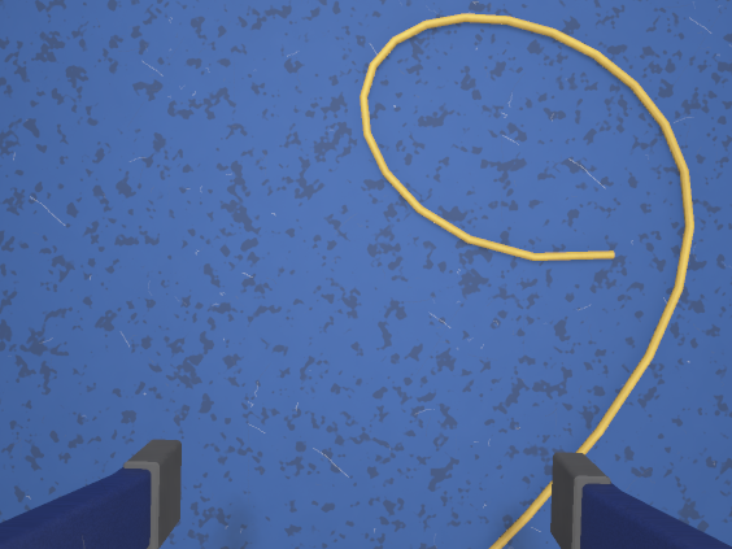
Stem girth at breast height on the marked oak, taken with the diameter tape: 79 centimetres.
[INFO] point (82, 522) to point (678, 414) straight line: 22 centimetres
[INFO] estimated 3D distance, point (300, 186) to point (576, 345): 14 centimetres
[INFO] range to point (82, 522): 11 centimetres
